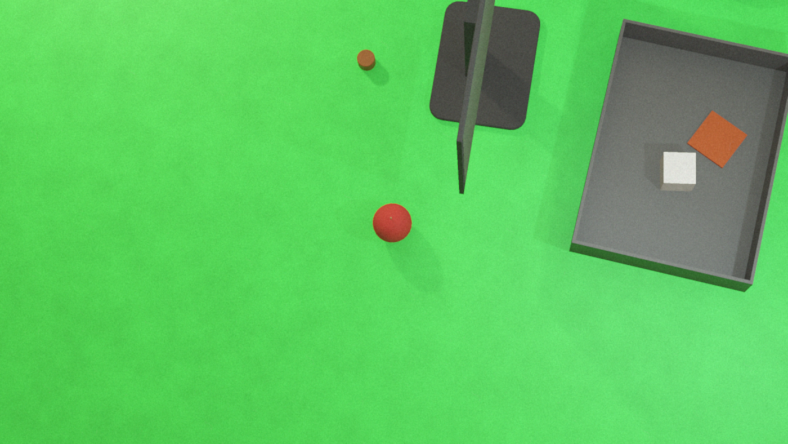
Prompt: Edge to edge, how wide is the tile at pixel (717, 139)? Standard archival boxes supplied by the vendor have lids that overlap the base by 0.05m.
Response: ~0.07m

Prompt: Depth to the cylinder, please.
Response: ~2.52m

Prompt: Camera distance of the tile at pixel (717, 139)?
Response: ~2.47m

